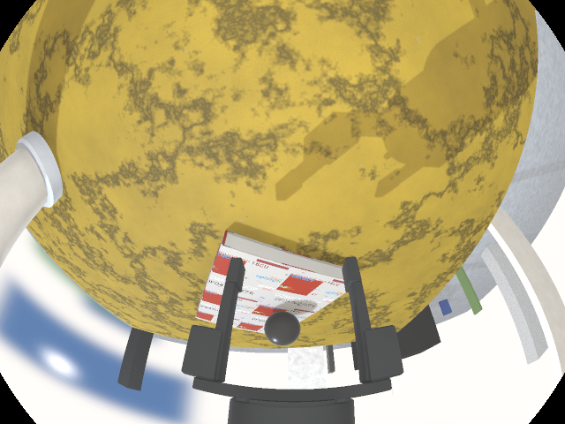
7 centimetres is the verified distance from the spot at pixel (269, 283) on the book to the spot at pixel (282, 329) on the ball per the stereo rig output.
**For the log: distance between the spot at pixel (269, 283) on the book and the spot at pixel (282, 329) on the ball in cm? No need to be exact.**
7

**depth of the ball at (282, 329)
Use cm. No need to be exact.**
22

